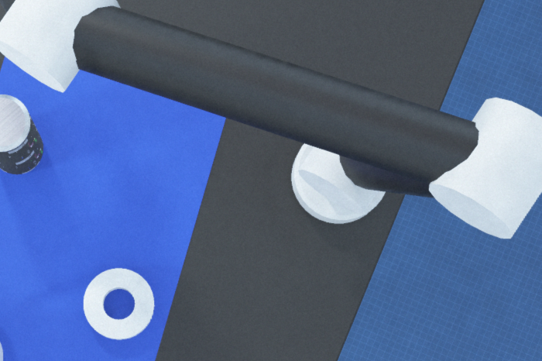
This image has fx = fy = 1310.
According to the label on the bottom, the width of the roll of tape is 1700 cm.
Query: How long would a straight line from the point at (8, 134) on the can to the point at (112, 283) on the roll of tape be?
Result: 19.4 cm
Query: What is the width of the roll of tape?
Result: 1700 cm can't be right. It looks like about 6.9 cm.
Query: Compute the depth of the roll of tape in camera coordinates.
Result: 129.2 cm
